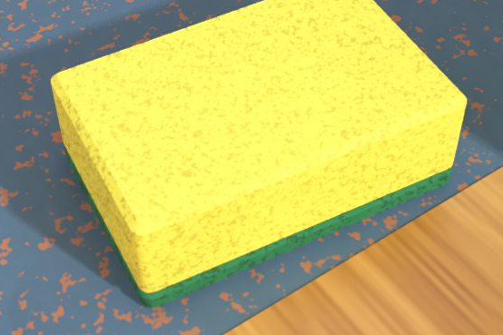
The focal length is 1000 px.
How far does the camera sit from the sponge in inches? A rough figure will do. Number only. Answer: 10
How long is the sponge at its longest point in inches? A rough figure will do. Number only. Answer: 4
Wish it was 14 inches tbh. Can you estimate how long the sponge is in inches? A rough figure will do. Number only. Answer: 4
